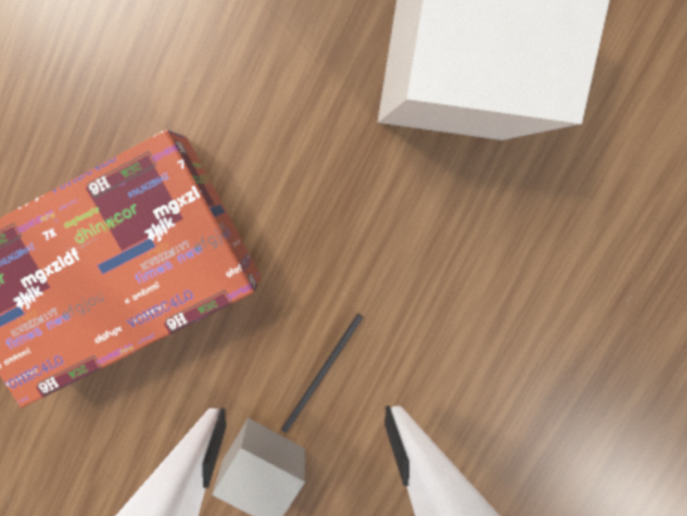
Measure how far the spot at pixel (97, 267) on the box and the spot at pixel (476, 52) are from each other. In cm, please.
Somewhere around 13.3 centimetres.

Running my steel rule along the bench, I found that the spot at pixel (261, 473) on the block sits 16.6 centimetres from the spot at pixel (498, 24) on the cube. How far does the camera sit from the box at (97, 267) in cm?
The camera is 13.9 centimetres from the box at (97, 267).

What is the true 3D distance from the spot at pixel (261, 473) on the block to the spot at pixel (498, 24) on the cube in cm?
16.6 centimetres

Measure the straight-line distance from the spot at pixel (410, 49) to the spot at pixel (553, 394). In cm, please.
15 centimetres

